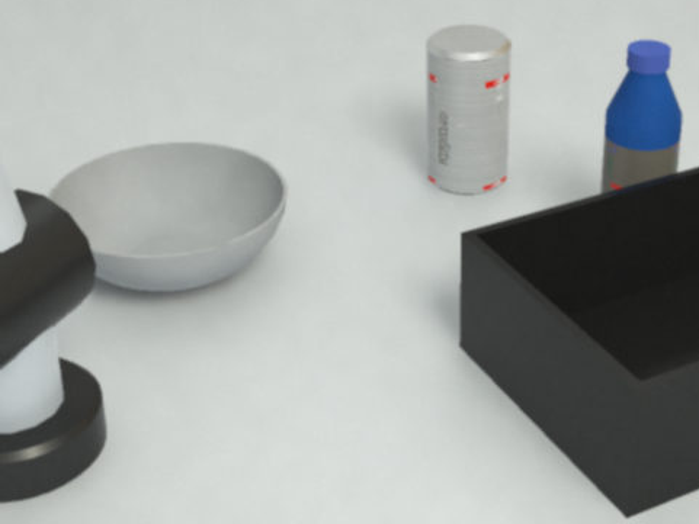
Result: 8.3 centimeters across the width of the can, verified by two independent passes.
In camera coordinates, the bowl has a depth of 140.4 centimeters.
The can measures 8.3 centimeters across.
